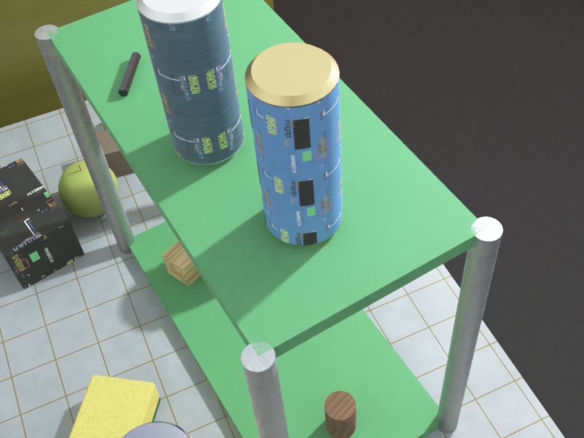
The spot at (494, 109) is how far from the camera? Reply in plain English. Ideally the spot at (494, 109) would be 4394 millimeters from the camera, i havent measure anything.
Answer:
The distance from the camera to the spot at (494, 109) is 2158 millimeters.
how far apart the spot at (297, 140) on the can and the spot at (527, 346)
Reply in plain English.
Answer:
The vector from the spot at (297, 140) on the can to the spot at (527, 346) has a length of 1388 millimeters.
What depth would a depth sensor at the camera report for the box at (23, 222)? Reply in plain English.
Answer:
The box at (23, 222) is at a depth of 883 millimeters.
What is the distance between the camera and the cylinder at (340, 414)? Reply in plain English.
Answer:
Along the camera's viewing axis, the cylinder at (340, 414) is 724 millimeters out.
